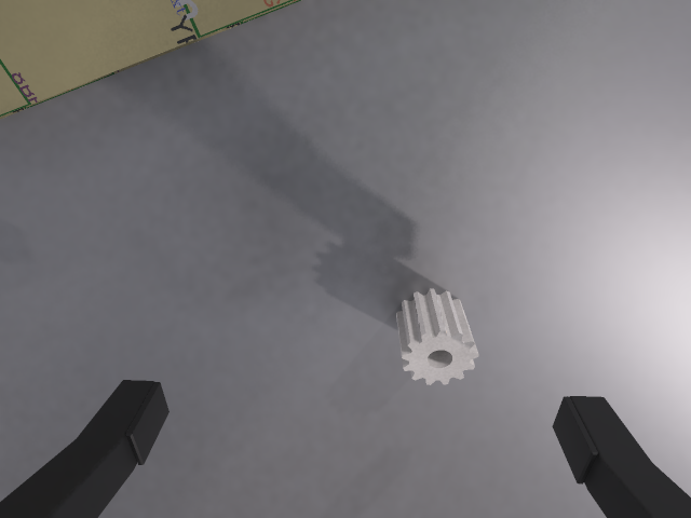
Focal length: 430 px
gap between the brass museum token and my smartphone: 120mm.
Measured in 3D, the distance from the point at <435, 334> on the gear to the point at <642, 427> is 111mm.
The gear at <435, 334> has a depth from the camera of 117mm.
